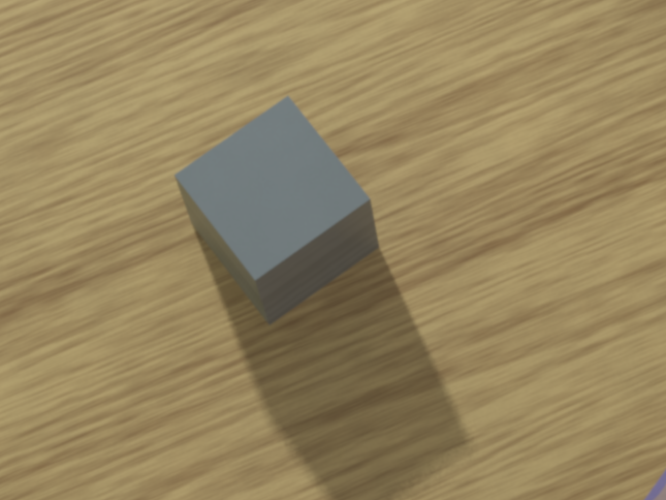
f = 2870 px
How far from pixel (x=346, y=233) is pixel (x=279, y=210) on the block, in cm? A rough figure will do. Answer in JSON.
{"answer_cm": 2}
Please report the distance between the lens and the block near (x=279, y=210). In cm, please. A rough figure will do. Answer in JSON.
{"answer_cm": 73}
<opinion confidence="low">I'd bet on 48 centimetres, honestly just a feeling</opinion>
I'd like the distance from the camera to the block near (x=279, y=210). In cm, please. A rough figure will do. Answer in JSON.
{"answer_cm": 73}
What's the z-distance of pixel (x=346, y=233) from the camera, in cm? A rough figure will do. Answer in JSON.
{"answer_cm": 74}
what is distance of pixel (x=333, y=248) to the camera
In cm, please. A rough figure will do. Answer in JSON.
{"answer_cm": 74}
